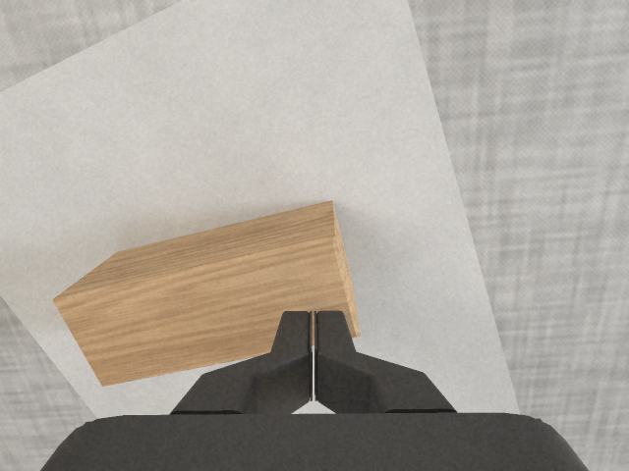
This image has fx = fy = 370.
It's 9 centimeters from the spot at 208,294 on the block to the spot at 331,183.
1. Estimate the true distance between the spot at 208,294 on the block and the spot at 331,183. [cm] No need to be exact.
9
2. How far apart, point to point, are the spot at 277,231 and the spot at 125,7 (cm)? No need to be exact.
13
